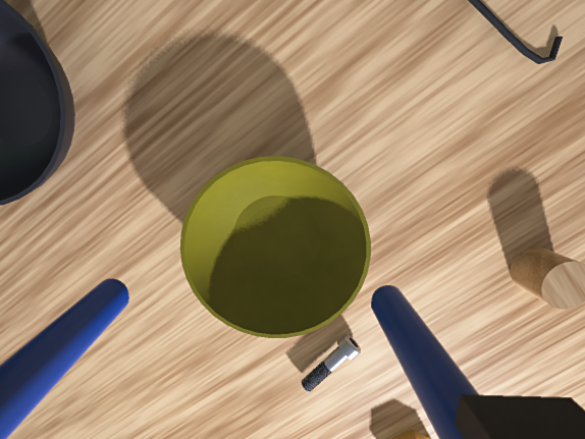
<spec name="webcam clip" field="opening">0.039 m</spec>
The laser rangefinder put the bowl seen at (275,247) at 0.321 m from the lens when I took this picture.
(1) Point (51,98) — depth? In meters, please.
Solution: 0.285 m
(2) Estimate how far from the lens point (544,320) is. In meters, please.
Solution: 0.349 m
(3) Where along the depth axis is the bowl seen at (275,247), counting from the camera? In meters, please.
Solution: 0.321 m
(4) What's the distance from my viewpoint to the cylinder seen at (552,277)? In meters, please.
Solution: 0.294 m
